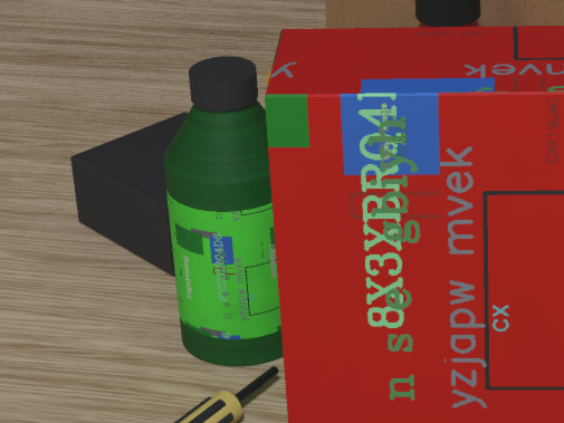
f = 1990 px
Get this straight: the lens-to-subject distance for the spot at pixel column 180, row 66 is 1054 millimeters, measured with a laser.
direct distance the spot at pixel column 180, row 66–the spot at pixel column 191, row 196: 304 millimeters
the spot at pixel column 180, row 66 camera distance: 1054 millimeters
